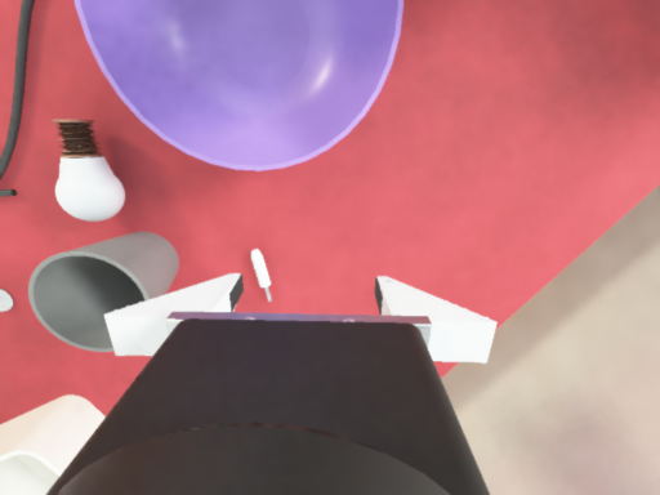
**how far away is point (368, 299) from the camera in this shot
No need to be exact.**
Approx. 0.32 m.

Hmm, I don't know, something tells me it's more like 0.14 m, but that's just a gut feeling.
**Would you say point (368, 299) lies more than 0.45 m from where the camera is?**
No.

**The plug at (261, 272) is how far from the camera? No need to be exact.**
Approx. 0.29 m.

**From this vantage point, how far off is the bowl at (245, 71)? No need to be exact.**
Approx. 0.24 m.

